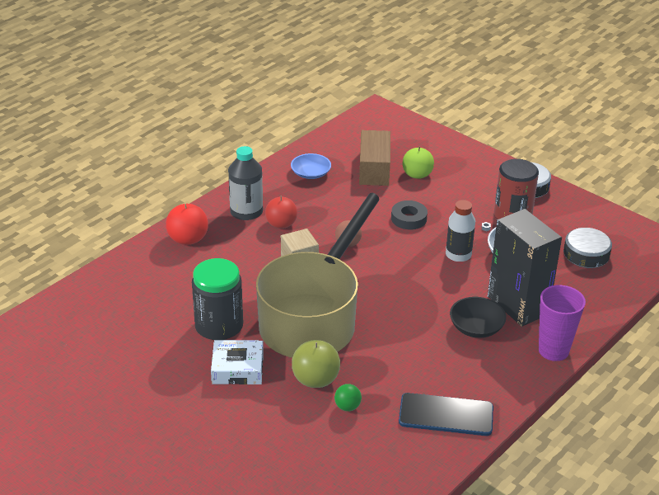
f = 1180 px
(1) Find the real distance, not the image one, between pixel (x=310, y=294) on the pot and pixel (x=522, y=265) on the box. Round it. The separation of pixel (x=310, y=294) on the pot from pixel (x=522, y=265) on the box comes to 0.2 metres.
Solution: 0.2 metres.
